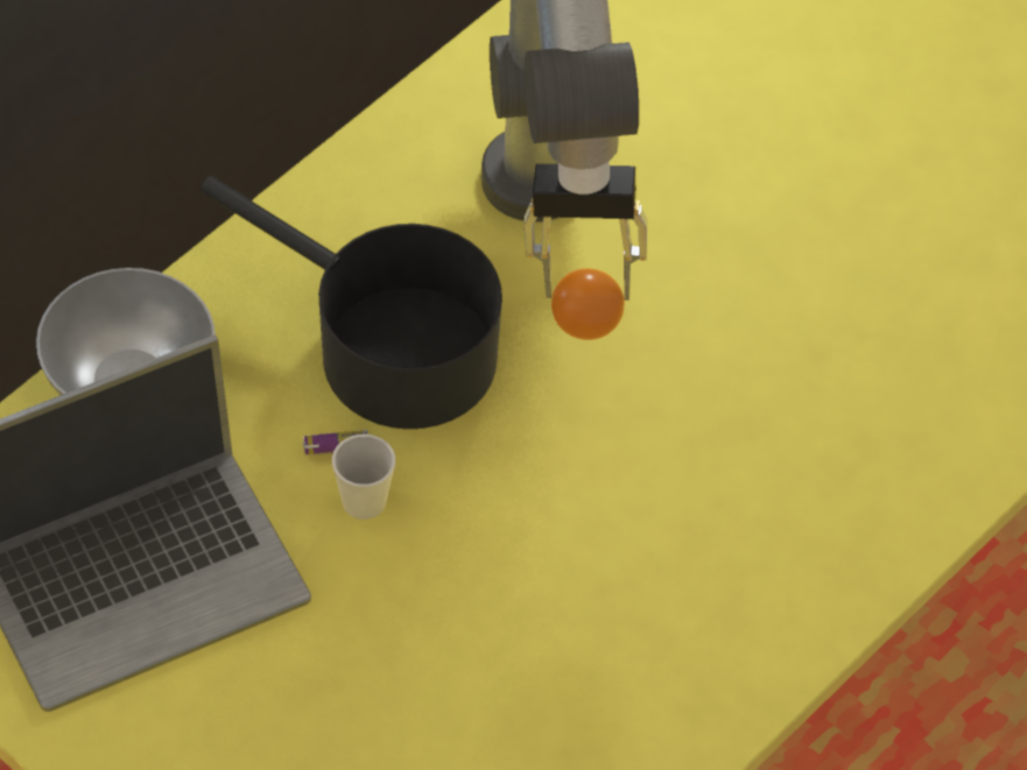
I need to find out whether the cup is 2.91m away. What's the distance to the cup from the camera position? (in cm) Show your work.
Real span: about 5.9 cm
Endpoints: (336, 477), (391, 477)
Span in the image = 391 - 336 = 55 px
Focal length: about 3700 px
Depth = focal length * real span / span in the image = 3700 * 5.9 / 55 = 396.9 cm
